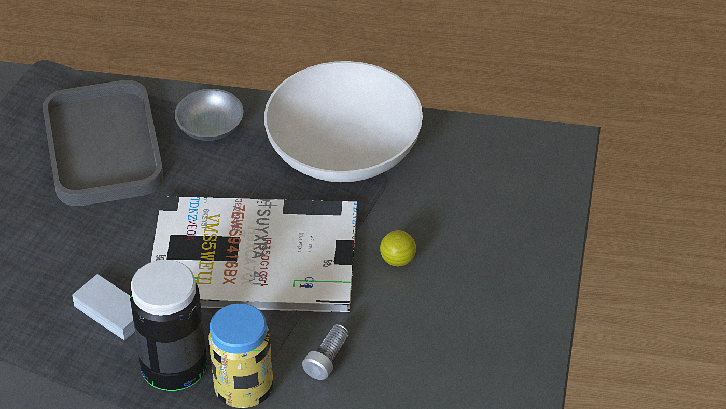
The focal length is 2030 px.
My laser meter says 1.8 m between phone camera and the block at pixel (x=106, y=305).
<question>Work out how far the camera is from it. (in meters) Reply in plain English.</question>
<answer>According to the information above, 1.8 m.</answer>
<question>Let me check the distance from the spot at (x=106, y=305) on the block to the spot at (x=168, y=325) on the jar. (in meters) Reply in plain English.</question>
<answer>I get 0.13 m.</answer>
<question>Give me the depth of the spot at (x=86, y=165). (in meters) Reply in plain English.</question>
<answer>1.94 m.</answer>
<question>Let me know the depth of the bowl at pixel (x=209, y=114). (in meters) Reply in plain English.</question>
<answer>1.98 m.</answer>
